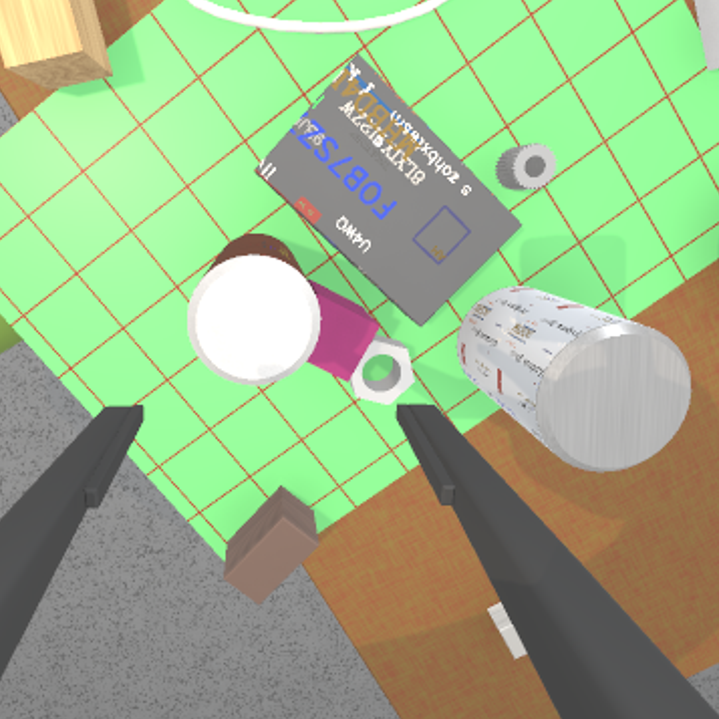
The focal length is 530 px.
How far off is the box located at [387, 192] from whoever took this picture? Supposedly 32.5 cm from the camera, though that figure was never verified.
29 cm
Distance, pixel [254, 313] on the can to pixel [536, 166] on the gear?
21.5 cm
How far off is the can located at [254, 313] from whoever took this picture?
19.8 cm
